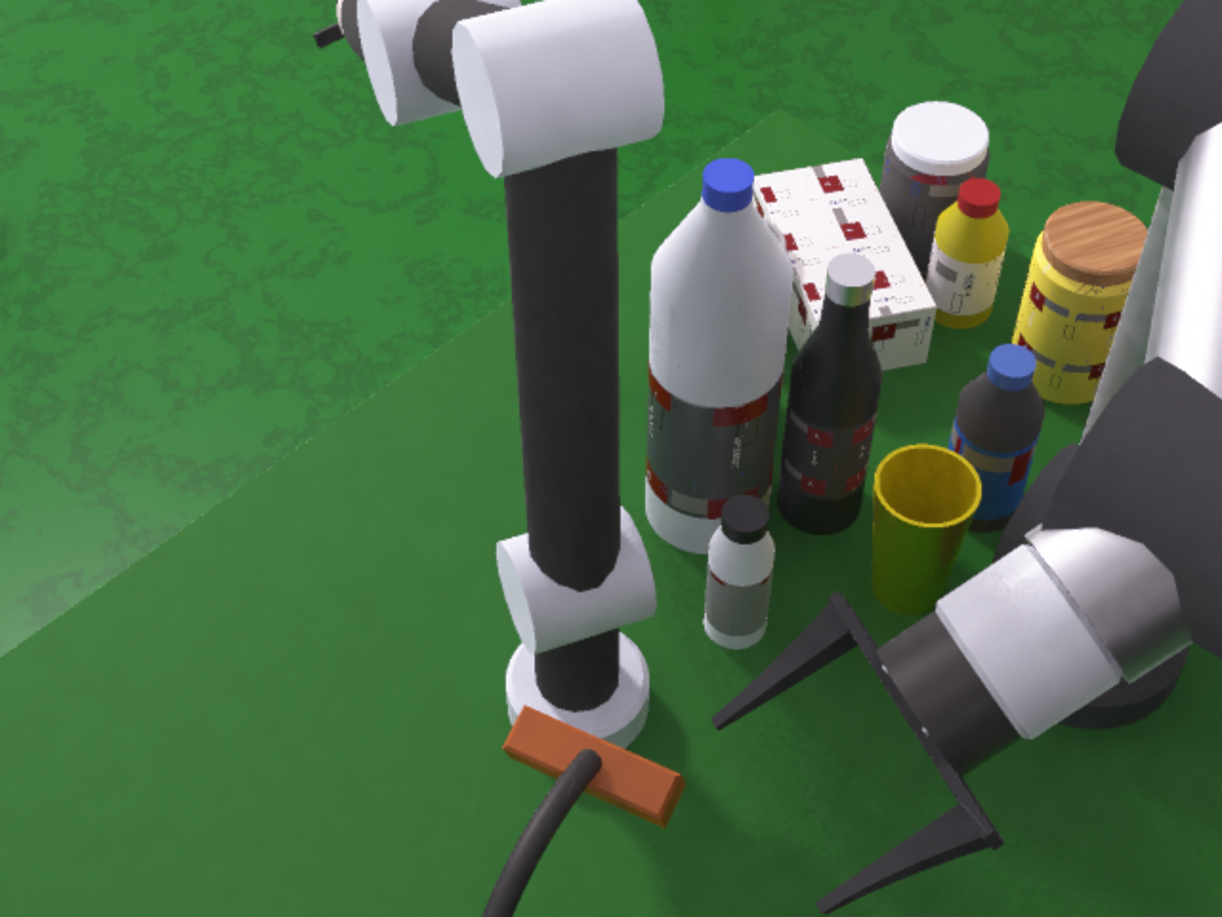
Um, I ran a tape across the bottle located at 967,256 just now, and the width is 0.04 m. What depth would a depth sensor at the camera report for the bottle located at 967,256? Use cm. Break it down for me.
Real size = 4.0 cm (given)
Opposite edges: (932, 246), (1001, 260)
Size in the image = √((1001 - 932)² + (260 - 246)²) = 70 px
Focal length ≈ 1870 px
Depth = focal length × real size / size in the image = 1870 × 4.0 / 70 = 106.9 cm
